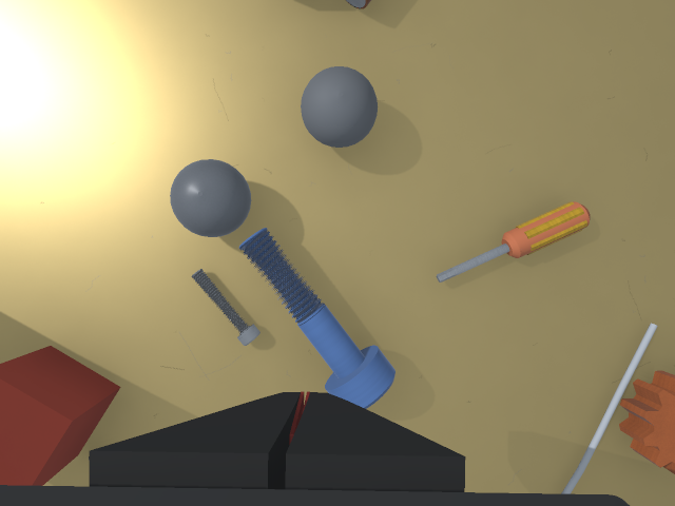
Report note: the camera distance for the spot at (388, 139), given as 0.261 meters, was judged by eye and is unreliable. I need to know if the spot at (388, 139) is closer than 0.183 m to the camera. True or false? False
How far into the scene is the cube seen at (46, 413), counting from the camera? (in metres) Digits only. 0.2
